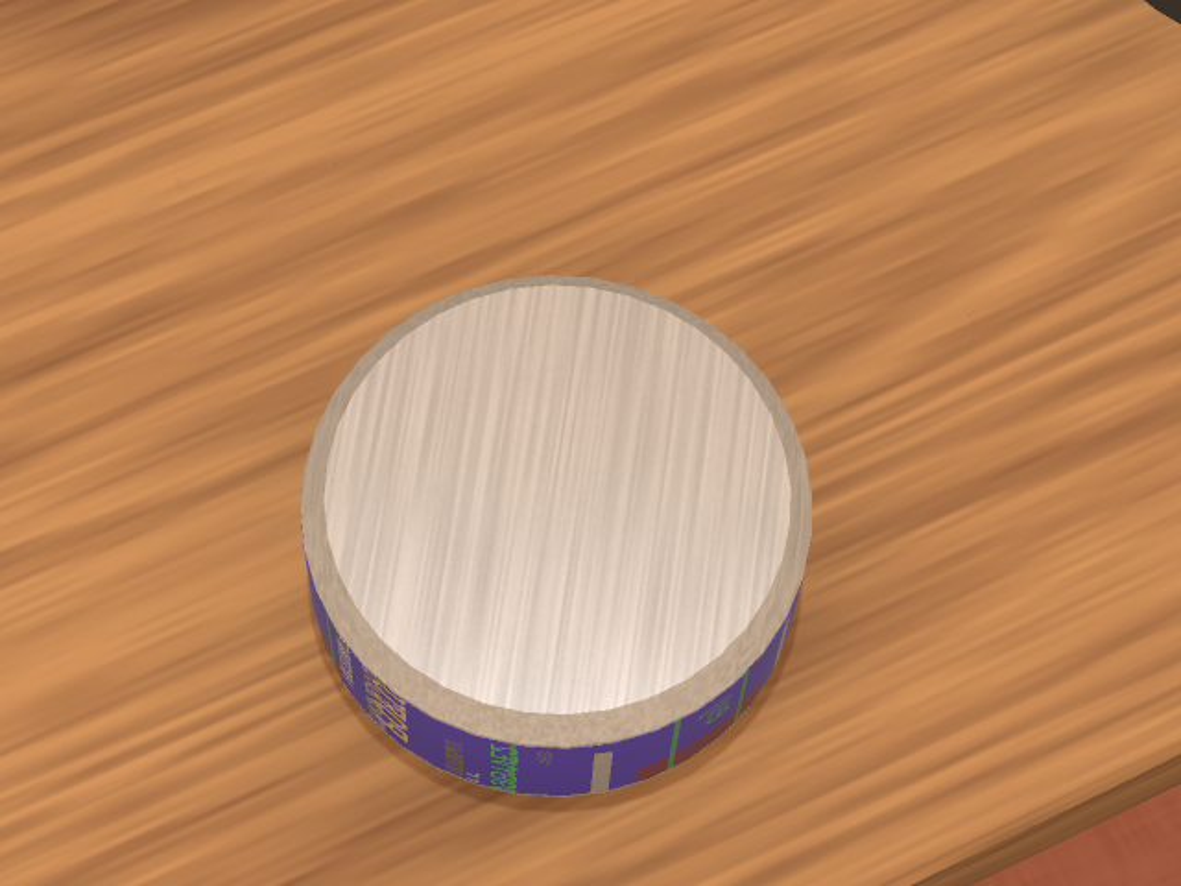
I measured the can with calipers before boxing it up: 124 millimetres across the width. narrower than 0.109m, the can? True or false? False
